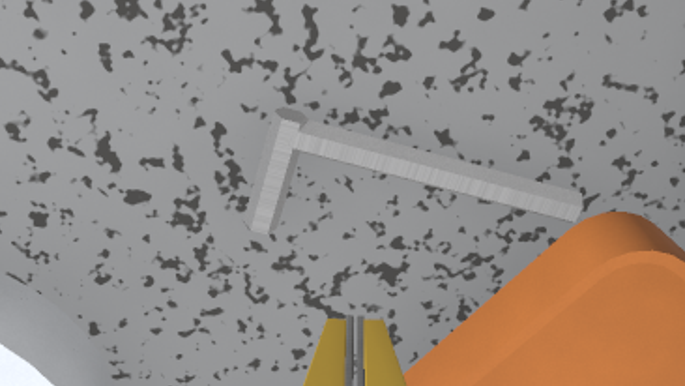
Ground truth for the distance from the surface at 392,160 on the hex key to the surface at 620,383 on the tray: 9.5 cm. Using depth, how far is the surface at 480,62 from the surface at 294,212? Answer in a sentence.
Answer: I get 5.6 cm.
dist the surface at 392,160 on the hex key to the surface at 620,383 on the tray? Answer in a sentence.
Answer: It's 9.5 cm.
